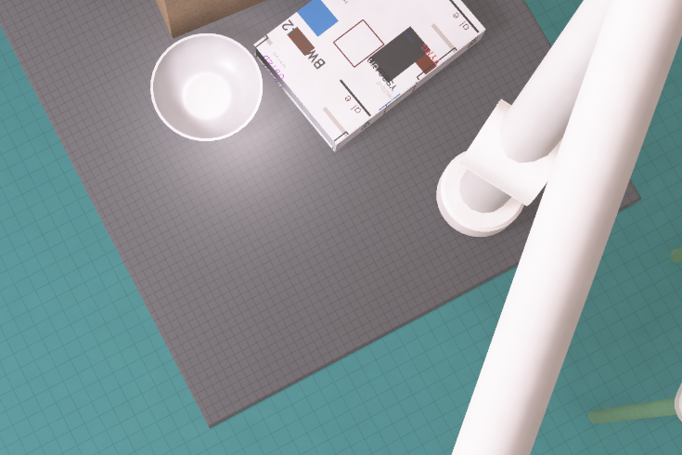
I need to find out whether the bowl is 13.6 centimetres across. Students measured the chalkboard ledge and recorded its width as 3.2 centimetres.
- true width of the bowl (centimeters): 12.8
